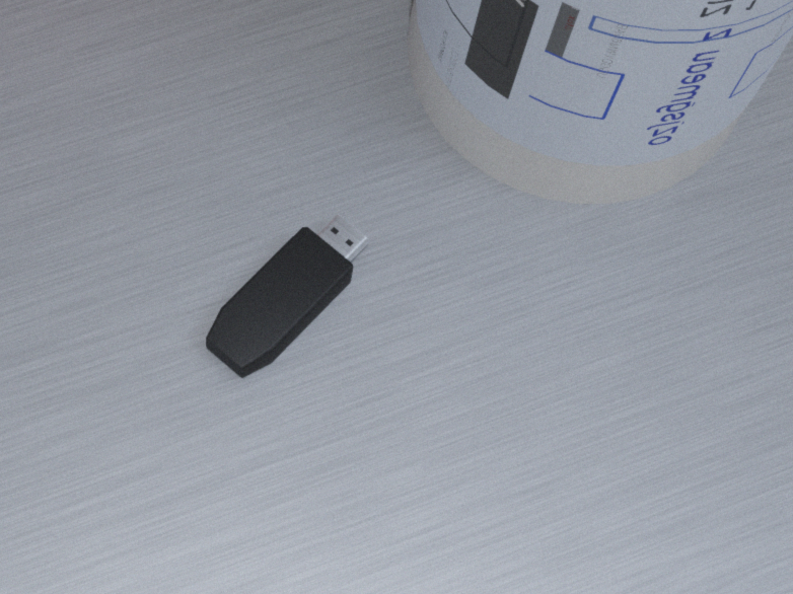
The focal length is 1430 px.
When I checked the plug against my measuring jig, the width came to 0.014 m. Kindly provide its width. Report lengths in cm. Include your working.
Actual size = 1.4 cm (given)
There's nothing to calculate: the width is 1.4 cm.
